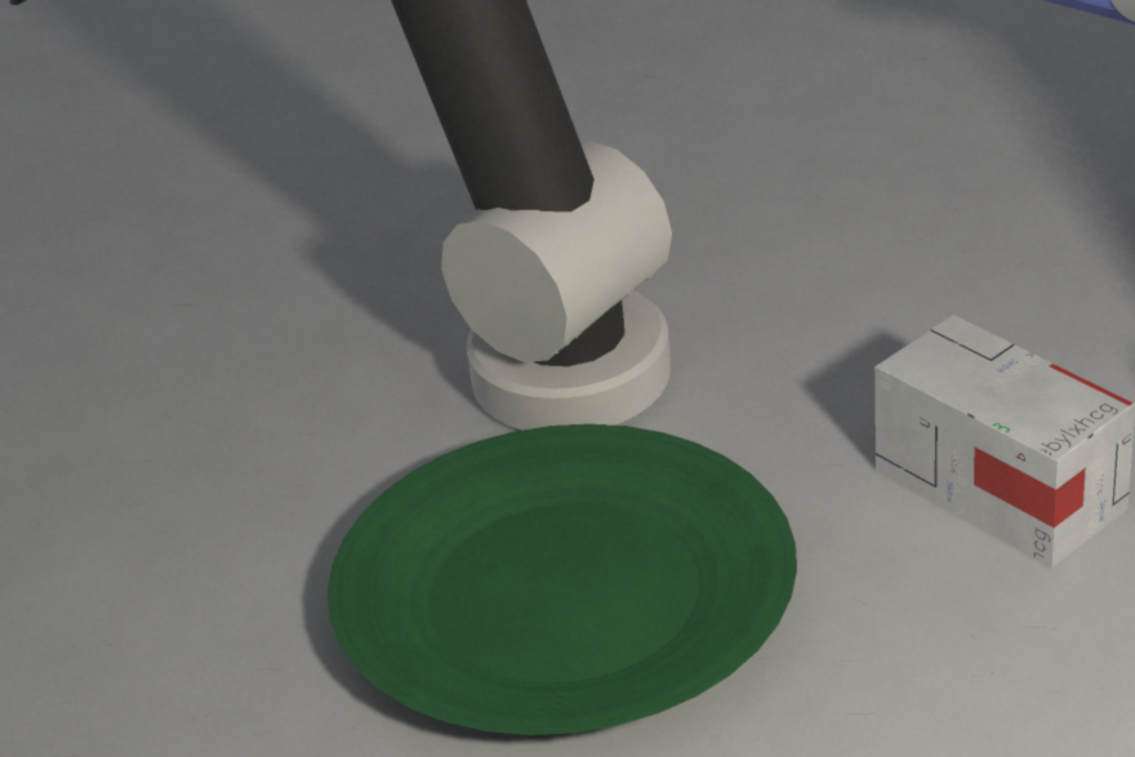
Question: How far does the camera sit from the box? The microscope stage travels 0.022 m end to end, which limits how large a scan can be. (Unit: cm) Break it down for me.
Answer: Physical size: about 9.9 cm
Endpoints: (961, 516), (1041, 357)
Apparent size = sqrt((1041 - 961)^2 + (516 - 357)^2) = 178 px
Focal length: about 2360 px
Depth = focal length * physical size / apparent size = 2360 * 9.9 / 178 = 131.3 cm
